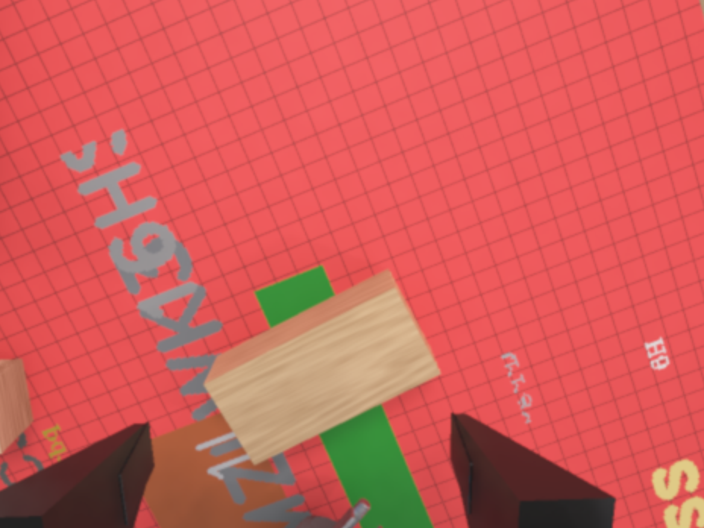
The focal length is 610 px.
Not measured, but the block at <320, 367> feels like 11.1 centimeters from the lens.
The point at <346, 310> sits 19.3 centimeters from the camera.
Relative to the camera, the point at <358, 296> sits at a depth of 20 centimeters.
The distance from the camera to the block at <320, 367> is 19.6 centimeters.
